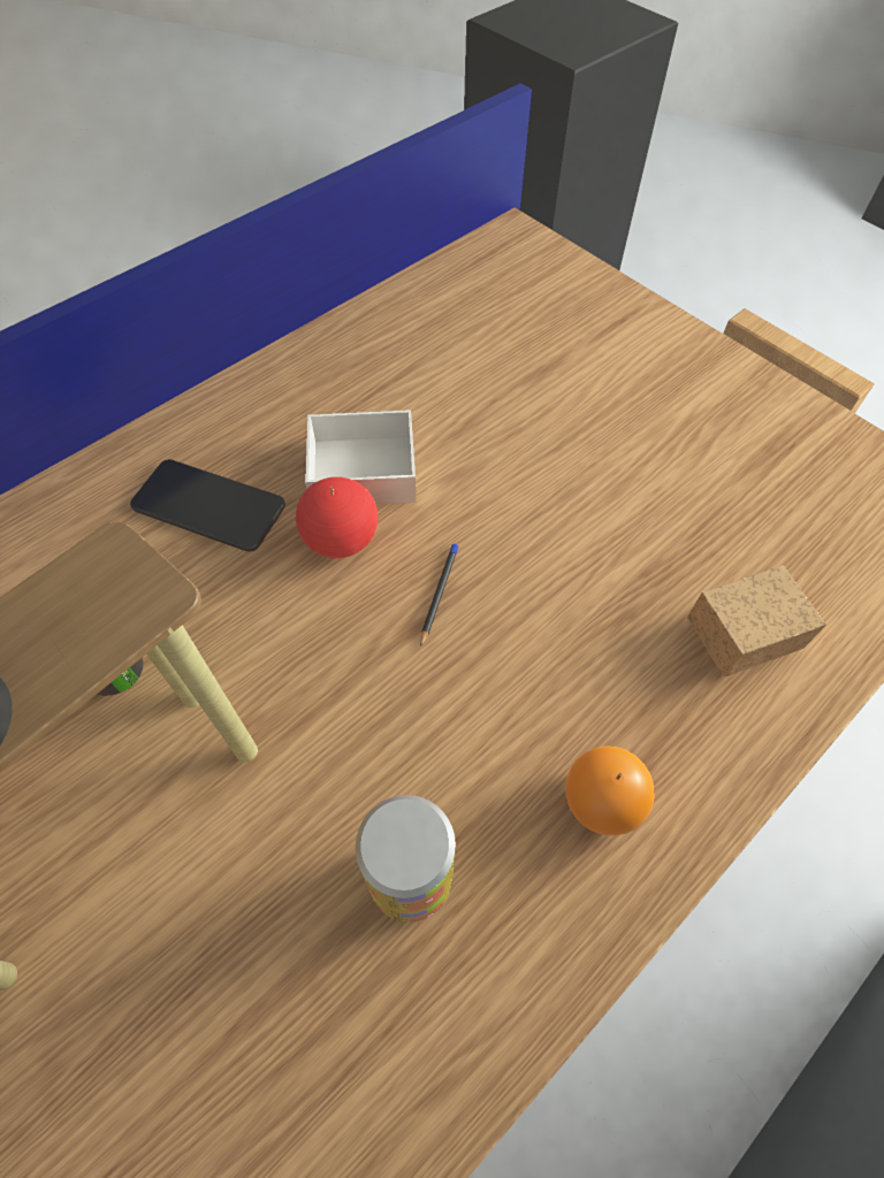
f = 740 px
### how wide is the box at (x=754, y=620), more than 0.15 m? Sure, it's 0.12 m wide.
No.

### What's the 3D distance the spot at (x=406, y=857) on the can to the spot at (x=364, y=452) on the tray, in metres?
0.575 m.

